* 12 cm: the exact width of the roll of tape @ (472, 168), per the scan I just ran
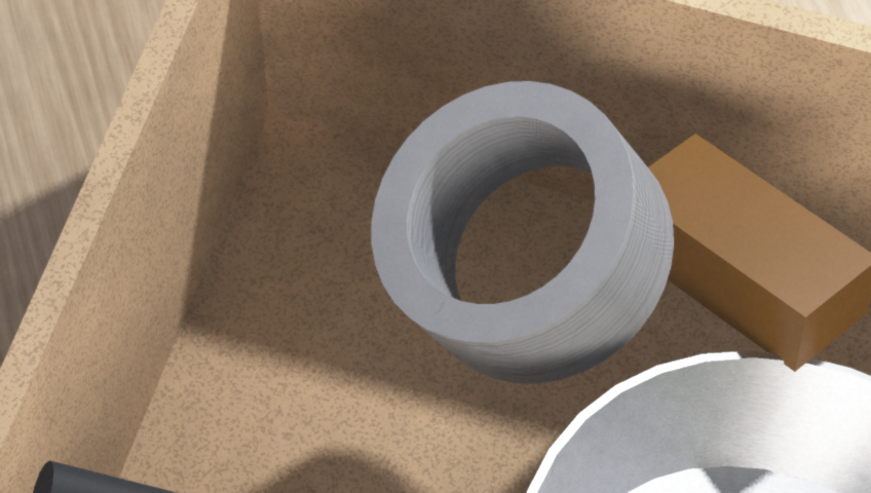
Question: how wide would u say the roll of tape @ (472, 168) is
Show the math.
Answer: Real size = 12.0 cm (from the question)
Answer: 12.0 cm
